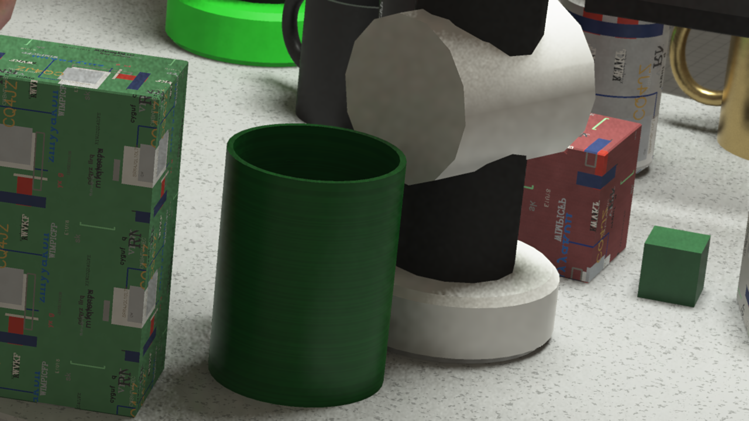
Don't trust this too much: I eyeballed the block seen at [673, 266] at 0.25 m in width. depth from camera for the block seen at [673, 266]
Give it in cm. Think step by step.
Physical size ≈ 3.4 cm
Edge pixels: (641, 260), (705, 272)
Apparent size = √((705 - 641)² + (272 - 260)²) = 65 px
Focal length ≈ 3160 px
Distance = focal length × physical size / apparent size = 3160 × 3.4 / 65 = 165.3 cm
